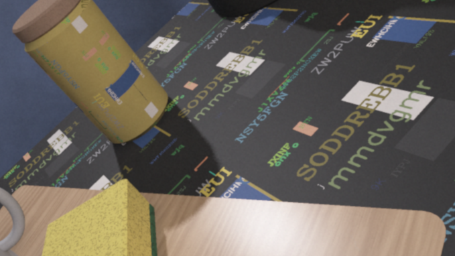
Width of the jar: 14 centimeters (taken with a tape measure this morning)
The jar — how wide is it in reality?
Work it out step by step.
Real span ≈ 14.0 cm, as given
Answer: 14.0 cm
